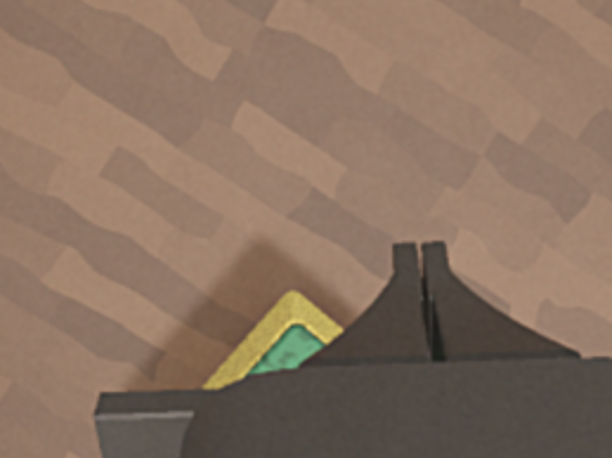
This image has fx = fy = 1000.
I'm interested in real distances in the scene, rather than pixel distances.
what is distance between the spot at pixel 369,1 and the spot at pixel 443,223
About 7.8 cm
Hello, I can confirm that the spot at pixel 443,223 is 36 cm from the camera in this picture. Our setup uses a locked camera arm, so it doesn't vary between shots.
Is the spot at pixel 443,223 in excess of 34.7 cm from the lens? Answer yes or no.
Yes
